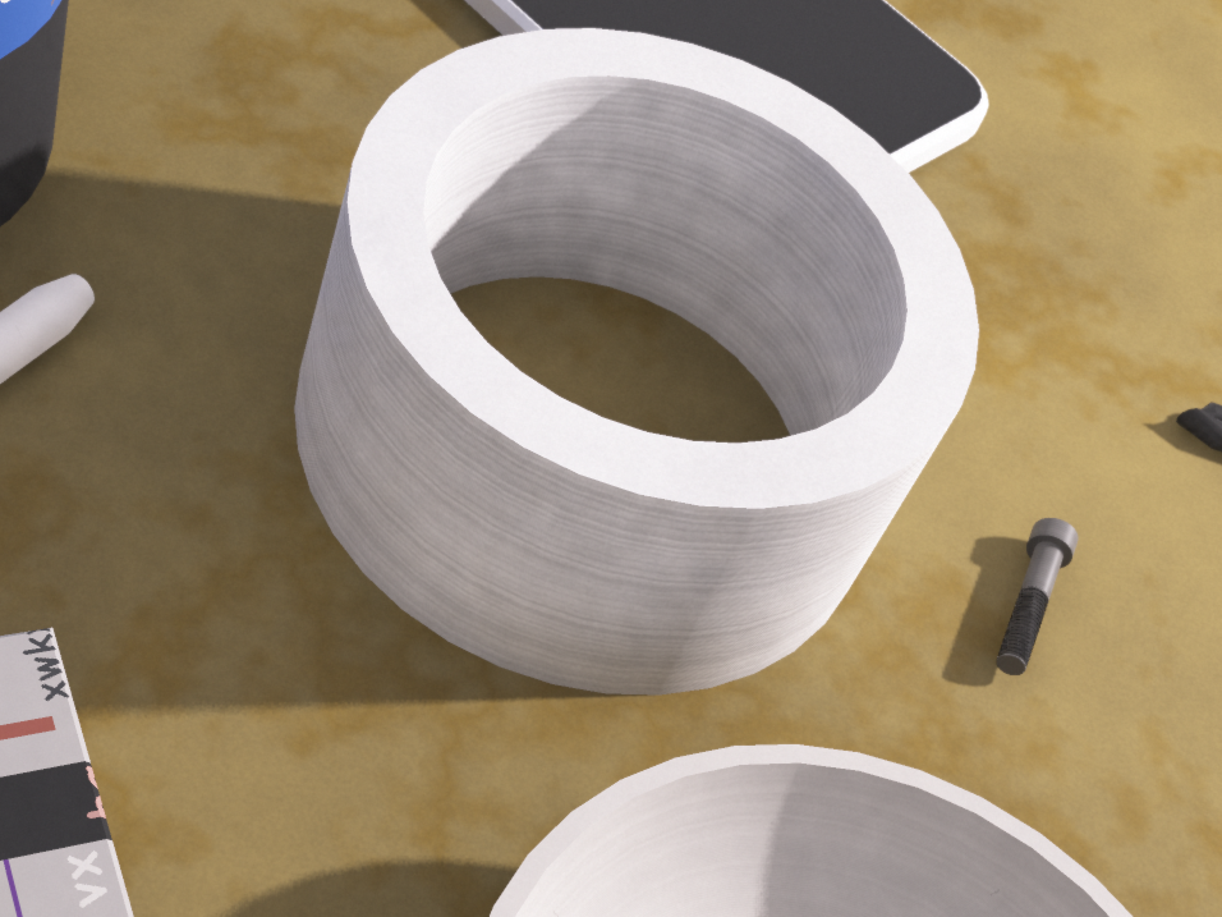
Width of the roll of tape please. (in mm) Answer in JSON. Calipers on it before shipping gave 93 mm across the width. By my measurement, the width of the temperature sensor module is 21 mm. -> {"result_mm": 93}
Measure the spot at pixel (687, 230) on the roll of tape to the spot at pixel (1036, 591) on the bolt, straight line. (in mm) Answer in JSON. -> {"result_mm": 85}
